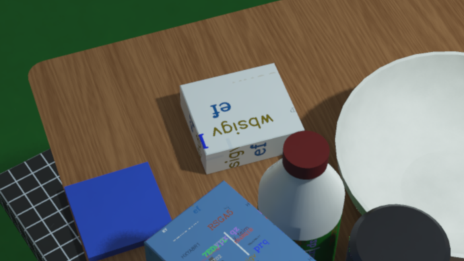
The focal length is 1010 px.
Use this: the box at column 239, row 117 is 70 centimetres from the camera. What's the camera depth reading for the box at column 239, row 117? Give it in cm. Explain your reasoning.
Distance = 70.0 cm, as given
So the depth is 70.0 cm.
